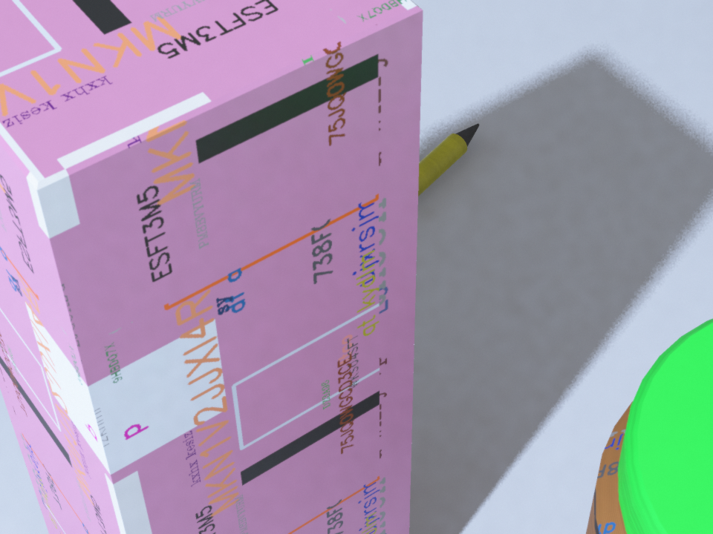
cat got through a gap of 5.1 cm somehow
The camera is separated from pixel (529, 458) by 44.1 cm.
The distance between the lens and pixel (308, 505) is 33.7 cm.
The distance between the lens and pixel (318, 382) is 30.5 cm.
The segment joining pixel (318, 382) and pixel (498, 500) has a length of 14.3 cm.
